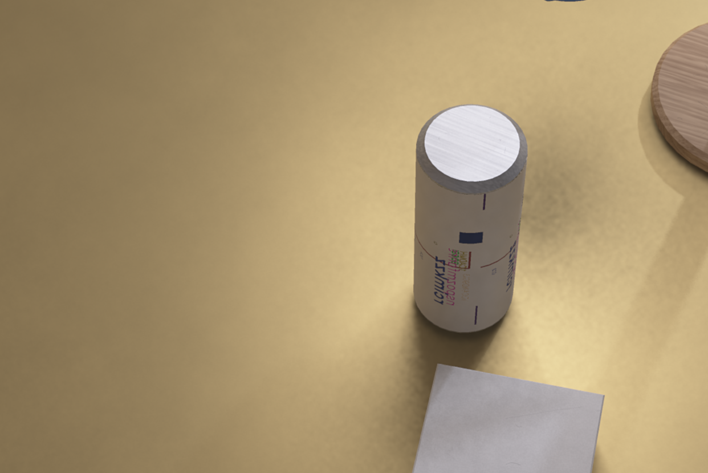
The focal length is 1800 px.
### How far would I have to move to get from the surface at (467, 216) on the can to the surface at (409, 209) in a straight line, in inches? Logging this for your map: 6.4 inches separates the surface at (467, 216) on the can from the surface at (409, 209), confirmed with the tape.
6.4

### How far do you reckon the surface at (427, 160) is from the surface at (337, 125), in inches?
8.6

